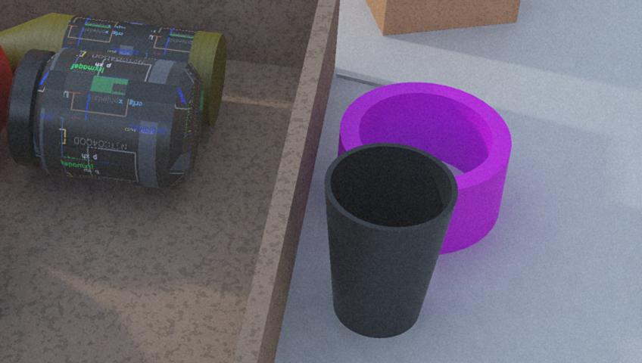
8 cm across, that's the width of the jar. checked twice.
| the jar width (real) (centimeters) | 8 |
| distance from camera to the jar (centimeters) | 83 |
